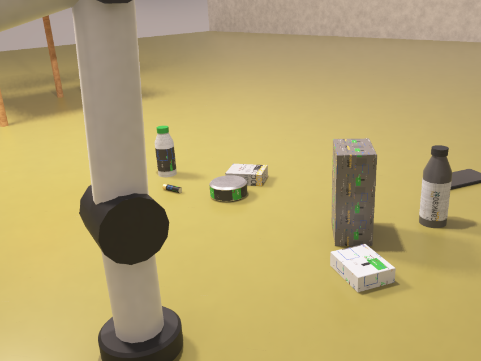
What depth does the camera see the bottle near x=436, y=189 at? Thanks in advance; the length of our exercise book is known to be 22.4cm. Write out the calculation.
True size ~ 15.8 cm
Opposite edges: (432, 227), (440, 145)
Size in the image = sqrt((440 - 432)**2 + (227 - 145)**2) = 82 px
Focal length ~ 490 px
Distance from the camera = focal length * true size / size in the image = 490 * 15.8 / 82 = 94.4 cm
